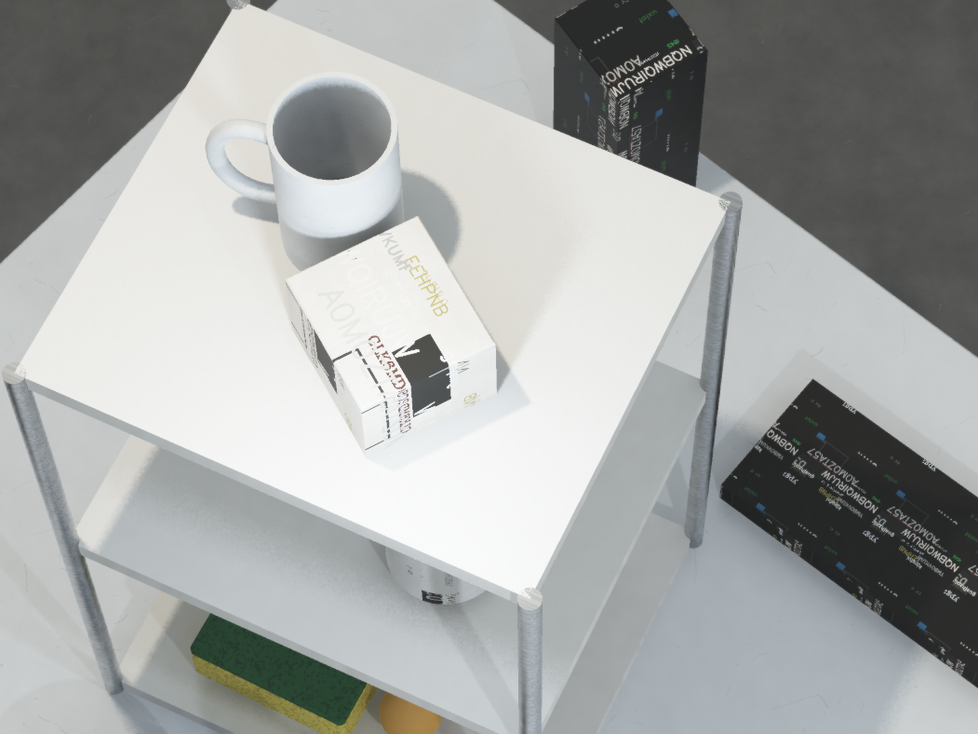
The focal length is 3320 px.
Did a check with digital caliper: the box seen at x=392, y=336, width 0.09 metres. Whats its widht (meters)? 0.09 metres.
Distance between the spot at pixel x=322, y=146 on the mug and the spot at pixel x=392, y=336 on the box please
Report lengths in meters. 0.13 metres.
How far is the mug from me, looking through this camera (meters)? 1.78 metres.
